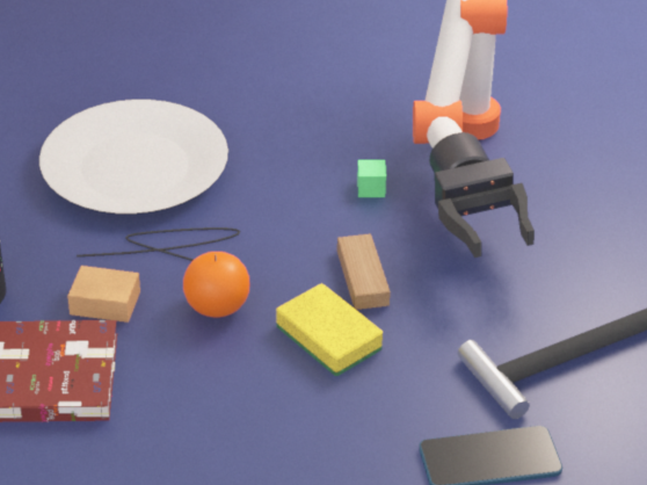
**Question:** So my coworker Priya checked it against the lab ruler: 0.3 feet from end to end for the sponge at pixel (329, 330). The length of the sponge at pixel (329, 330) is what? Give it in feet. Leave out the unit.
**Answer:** 0.3

